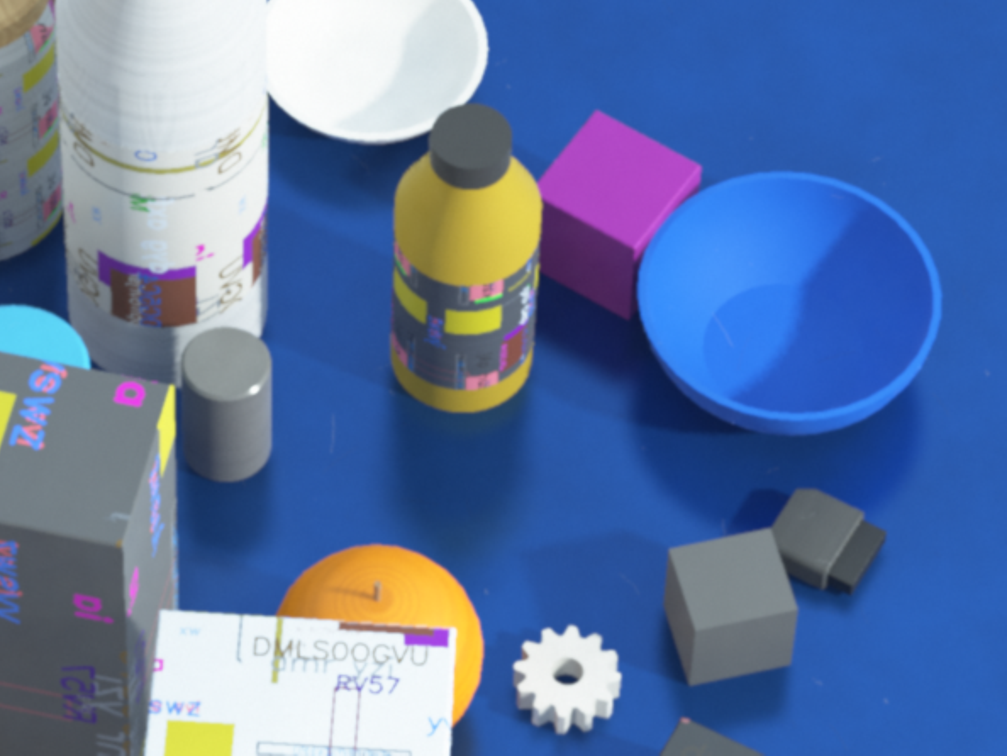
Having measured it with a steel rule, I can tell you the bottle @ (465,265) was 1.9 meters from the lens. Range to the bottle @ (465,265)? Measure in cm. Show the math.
Depth = 190.0 cm (given)
So the depth is 190.0 cm.
